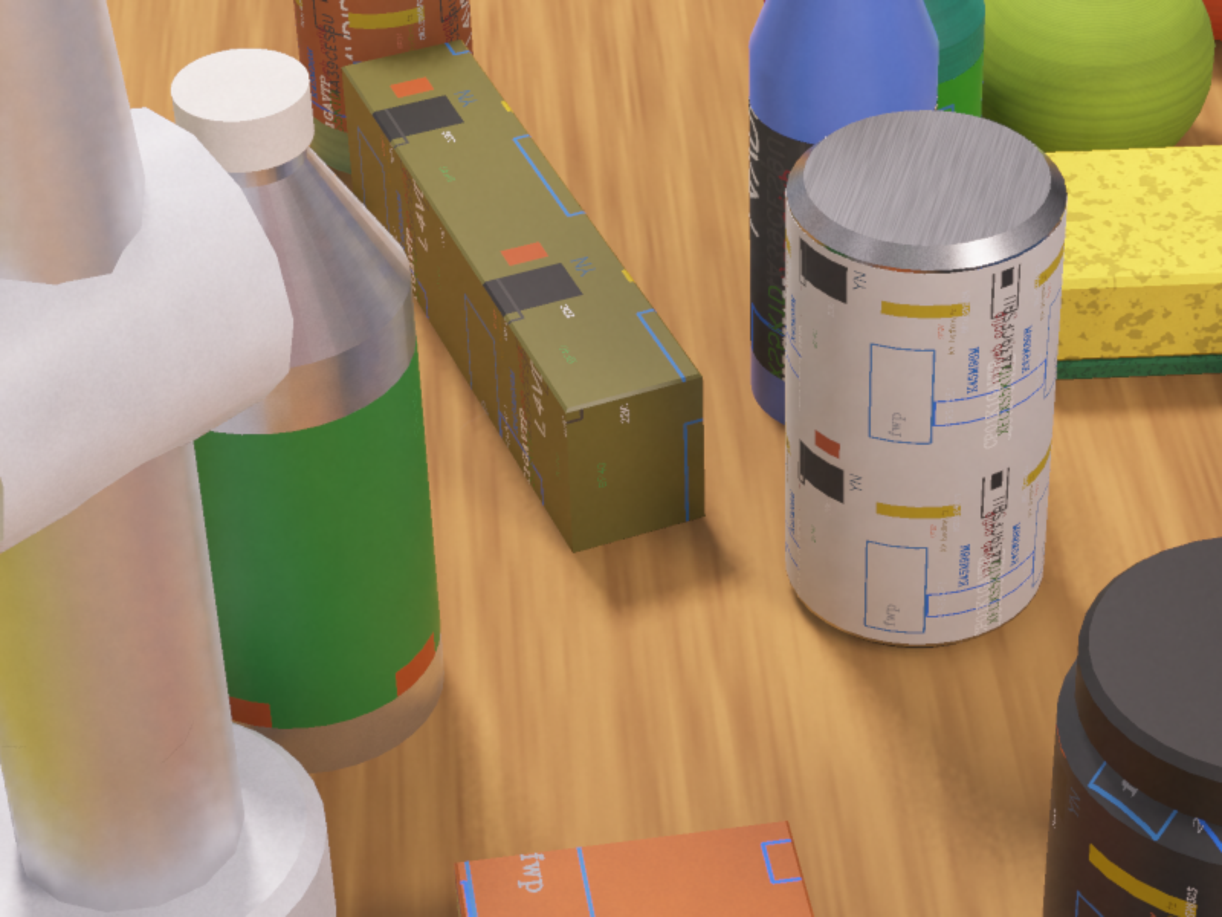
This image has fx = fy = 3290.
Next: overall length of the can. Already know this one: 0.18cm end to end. That 0.18cm doesn't fit this picture. I'd estimate 13.3cm.
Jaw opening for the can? 6.5cm
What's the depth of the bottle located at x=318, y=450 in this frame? 73.9cm
